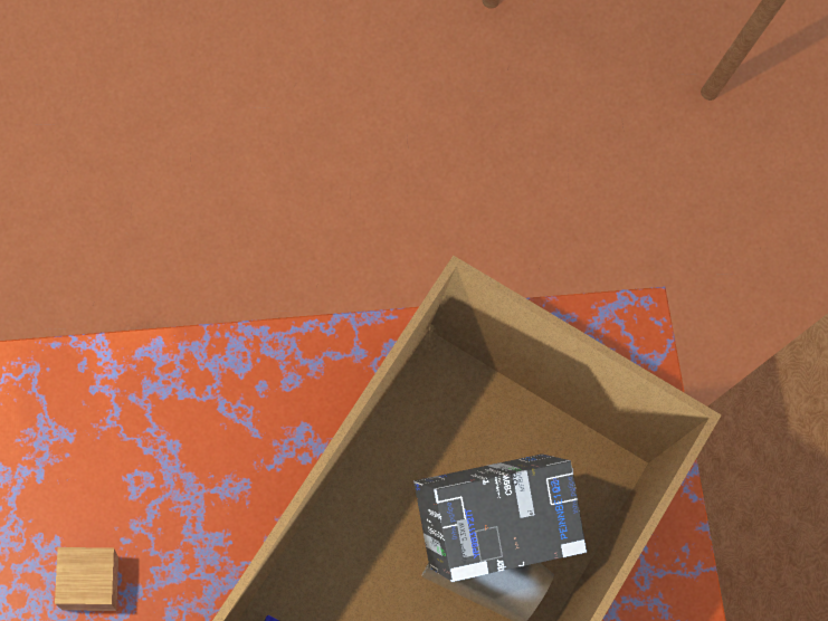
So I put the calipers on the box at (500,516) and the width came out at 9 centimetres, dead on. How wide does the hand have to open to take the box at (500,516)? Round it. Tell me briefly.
9 centimetres wide.
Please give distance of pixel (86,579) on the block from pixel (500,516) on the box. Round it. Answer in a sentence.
It comes to 38 centimetres.
